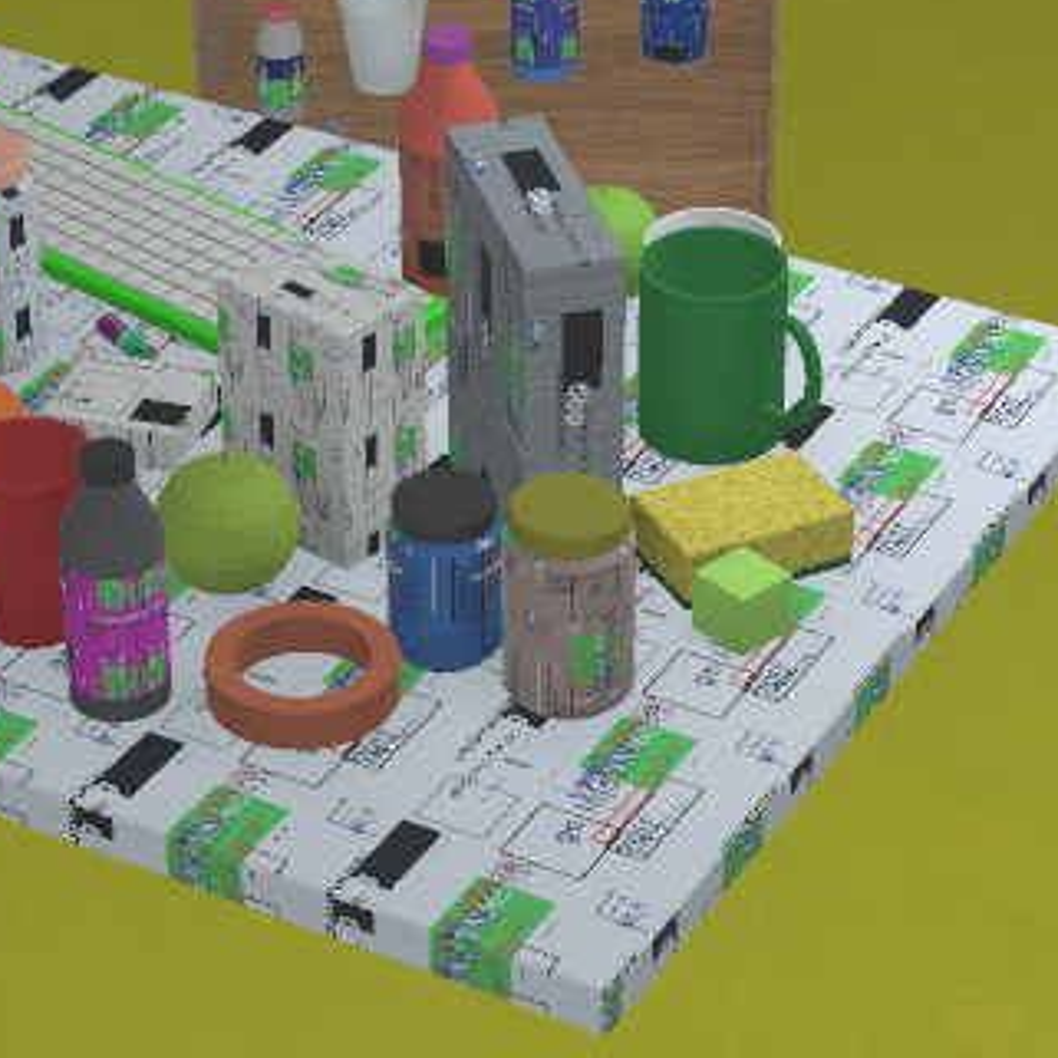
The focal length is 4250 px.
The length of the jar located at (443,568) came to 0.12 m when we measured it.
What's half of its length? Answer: That would be 0.06 m.
